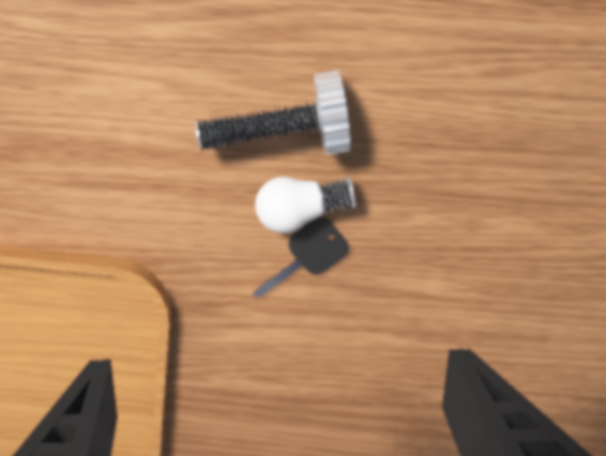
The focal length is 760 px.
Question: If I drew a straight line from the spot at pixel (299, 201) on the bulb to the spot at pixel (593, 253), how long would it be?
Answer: About 16.7 cm.

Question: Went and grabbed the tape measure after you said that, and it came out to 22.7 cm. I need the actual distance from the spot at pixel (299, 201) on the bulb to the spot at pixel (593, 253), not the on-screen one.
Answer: 22.7 cm.

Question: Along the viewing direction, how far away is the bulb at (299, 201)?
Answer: About 51.2 cm.

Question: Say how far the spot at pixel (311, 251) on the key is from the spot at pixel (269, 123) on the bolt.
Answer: About 11.1 cm.

